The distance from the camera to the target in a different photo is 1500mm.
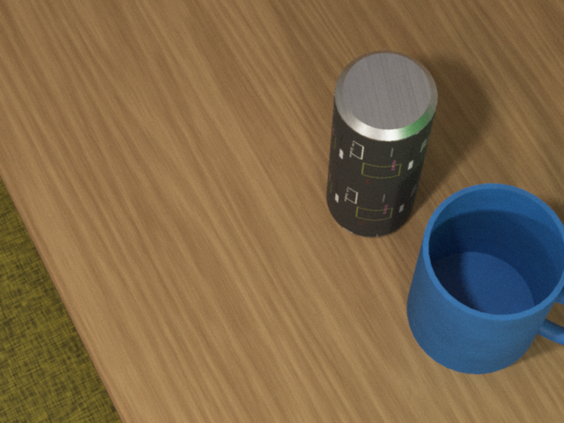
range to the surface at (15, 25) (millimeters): 848
